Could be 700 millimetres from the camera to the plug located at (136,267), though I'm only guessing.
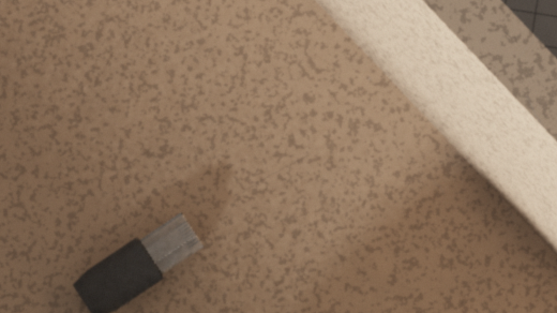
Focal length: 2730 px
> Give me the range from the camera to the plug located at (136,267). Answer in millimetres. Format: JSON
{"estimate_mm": 808}
